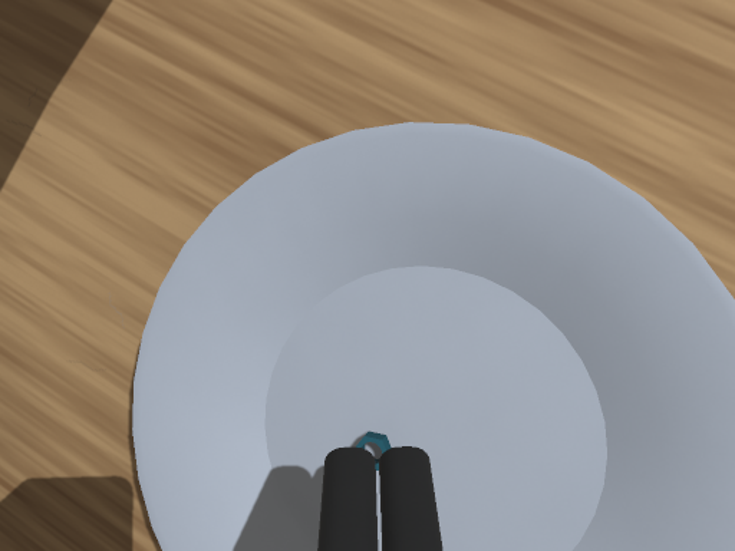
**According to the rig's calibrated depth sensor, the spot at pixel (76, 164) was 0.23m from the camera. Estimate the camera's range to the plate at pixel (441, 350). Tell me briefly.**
0.195m.

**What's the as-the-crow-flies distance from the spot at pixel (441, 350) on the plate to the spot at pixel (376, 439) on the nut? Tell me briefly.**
0.032m

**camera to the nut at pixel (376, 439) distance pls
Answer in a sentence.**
It's 0.198m away.

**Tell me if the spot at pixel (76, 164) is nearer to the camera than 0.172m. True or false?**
False.

